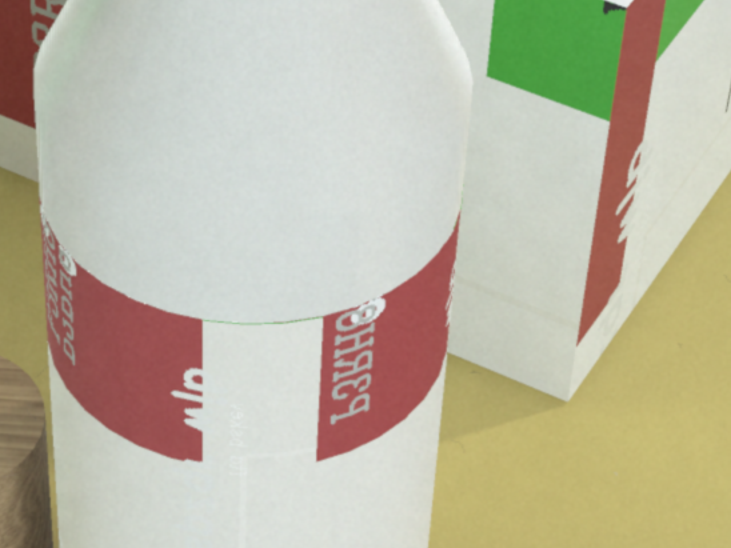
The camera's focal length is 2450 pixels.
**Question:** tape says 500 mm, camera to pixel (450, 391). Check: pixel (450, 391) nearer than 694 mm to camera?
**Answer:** yes

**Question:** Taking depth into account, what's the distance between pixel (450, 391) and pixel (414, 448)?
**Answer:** It comes to 117 mm.

